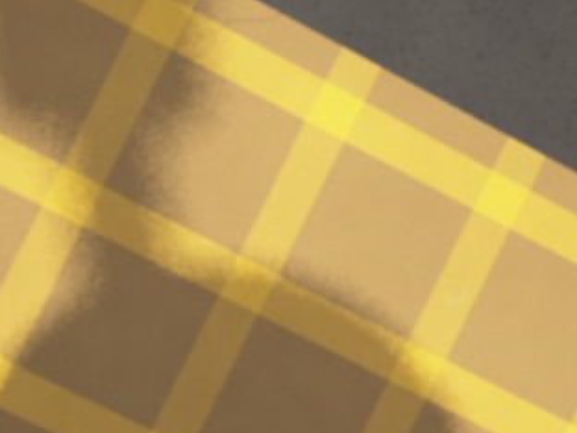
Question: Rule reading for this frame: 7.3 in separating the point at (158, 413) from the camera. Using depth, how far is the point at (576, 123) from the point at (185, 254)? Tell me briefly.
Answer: 25.4 in

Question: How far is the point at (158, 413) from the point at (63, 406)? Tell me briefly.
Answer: Straight line: 0.7 in.

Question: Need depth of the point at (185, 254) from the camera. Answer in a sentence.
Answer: That's 7.4 in.

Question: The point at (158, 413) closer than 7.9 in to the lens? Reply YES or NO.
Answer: YES

